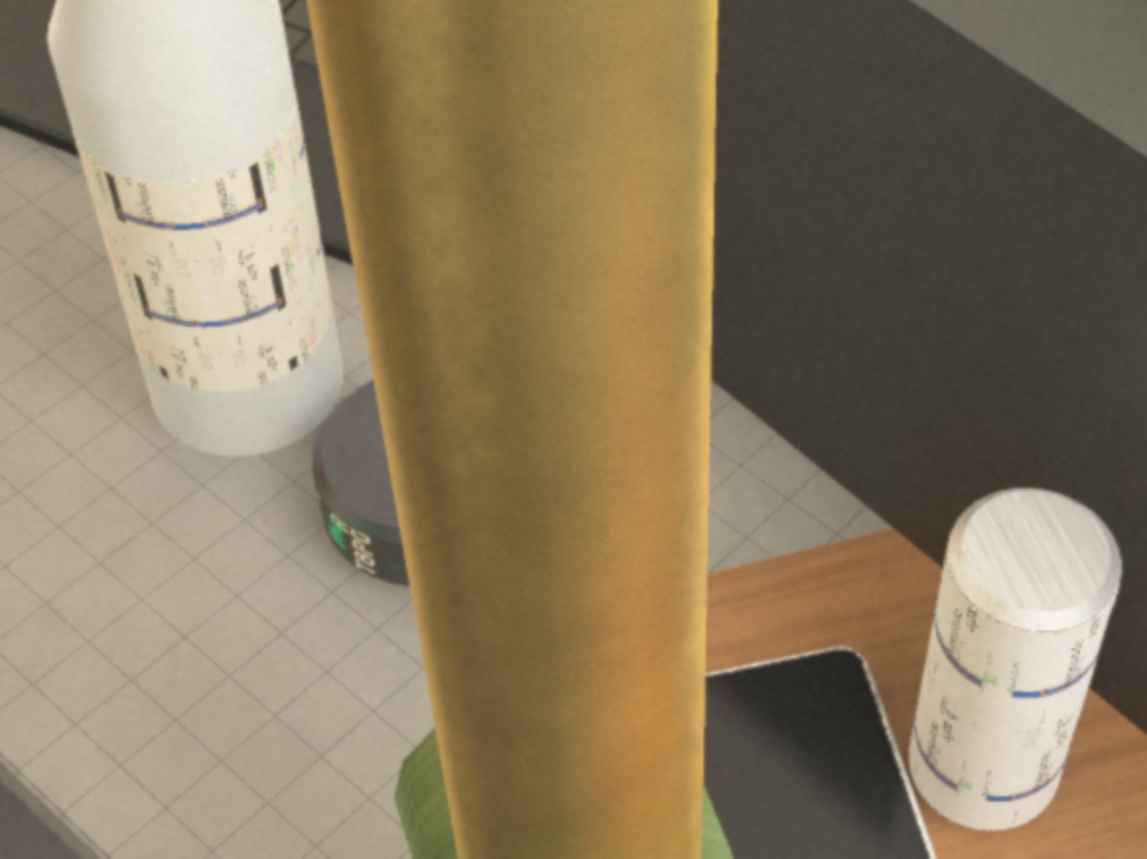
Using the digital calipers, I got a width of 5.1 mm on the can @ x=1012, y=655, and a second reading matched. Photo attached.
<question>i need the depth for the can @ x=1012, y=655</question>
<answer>63.8 cm</answer>
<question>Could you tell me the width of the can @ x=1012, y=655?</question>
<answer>About 5.1 cm, going by the photo. Is 5.1 mm a typo?</answer>
